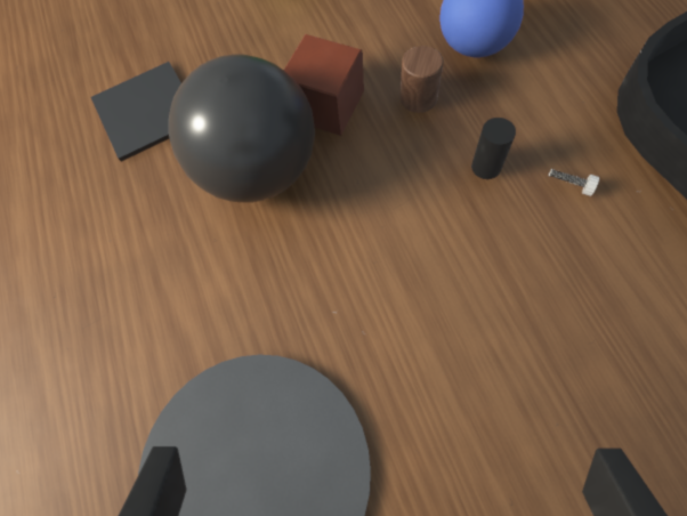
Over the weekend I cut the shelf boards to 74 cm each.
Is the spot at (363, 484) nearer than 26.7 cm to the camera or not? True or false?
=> True
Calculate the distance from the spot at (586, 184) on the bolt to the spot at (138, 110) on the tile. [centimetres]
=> It's about 24 cm.
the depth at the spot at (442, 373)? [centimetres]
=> The spot at (442, 373) sits about 22.3 cm away.
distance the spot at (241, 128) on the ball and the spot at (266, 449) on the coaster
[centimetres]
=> roughly 13.1 cm
